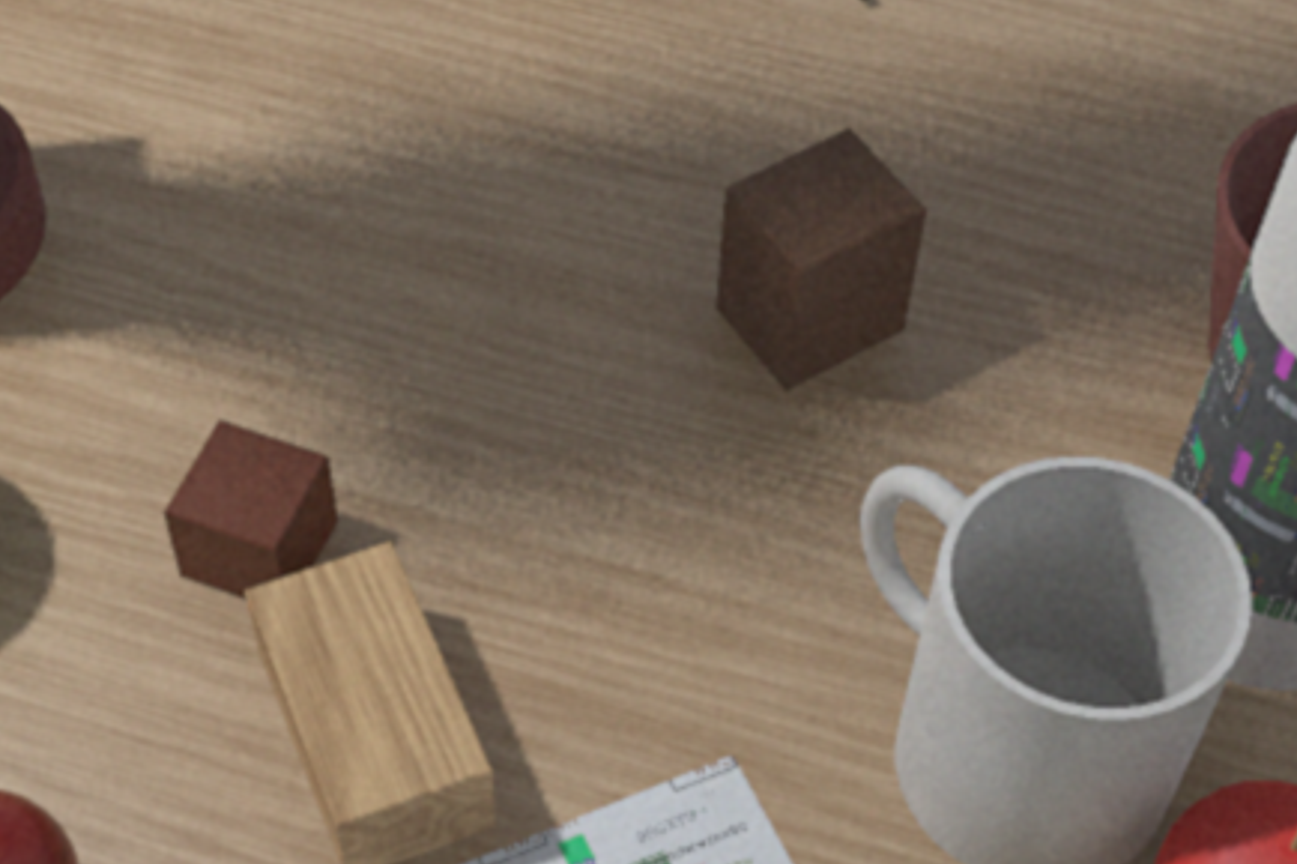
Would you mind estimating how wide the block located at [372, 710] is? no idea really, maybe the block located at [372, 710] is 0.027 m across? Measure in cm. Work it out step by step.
Distance ≈ 69.4 cm
Endpoints: (294, 737), (450, 677)
Apparent size = √((450 − 294)² + (737 − 677)²) = 167 px
Focal length ≈ 2370 px
Real size = distance × apparent size ÷ focal length = 69.4 × 167 ÷ 2370 = 4.9 cm
